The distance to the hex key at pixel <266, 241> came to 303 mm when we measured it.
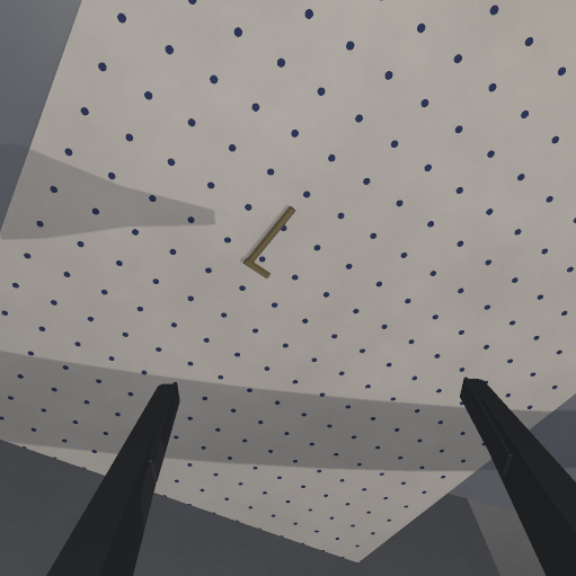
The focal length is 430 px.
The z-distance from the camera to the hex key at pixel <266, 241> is 303 mm.
